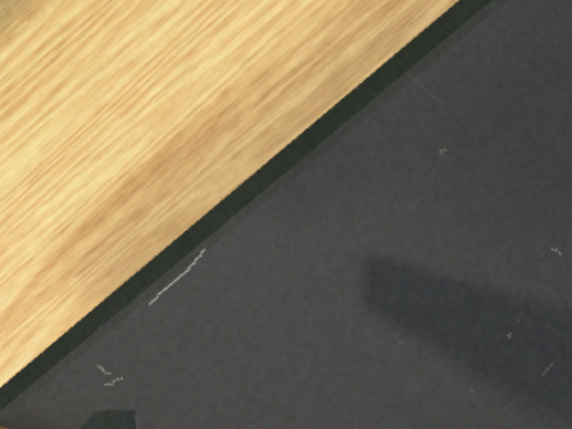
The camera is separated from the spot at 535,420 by 20.2 cm.
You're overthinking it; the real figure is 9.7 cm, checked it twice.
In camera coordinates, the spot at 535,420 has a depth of 9.7 cm.
